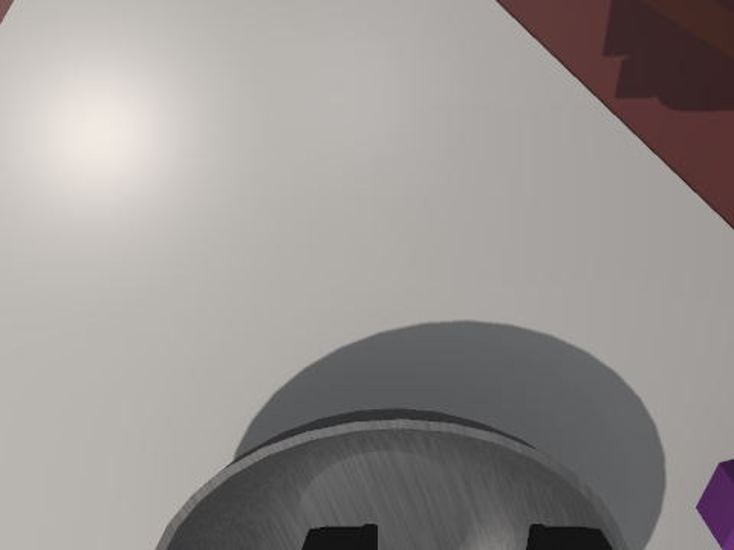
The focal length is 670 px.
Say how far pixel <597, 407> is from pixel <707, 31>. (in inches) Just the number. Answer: 5
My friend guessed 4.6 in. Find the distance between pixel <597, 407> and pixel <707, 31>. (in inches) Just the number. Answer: 5
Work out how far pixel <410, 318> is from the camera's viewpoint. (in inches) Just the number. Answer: 8.7
